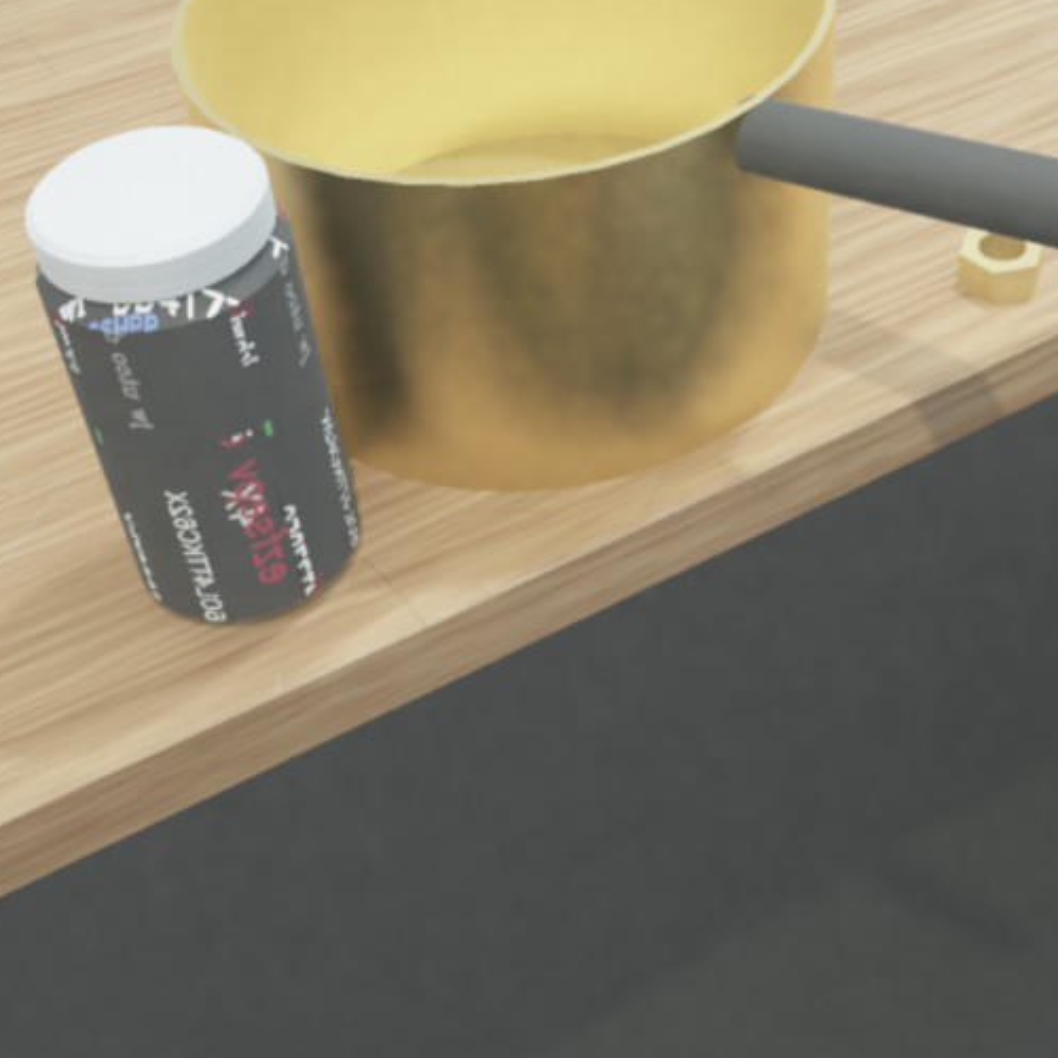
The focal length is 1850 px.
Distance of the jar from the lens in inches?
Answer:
18.1 inches.
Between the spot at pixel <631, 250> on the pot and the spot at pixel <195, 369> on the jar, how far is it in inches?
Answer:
4.8 inches.
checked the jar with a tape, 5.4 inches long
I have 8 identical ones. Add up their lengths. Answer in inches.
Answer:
43.2 inches.
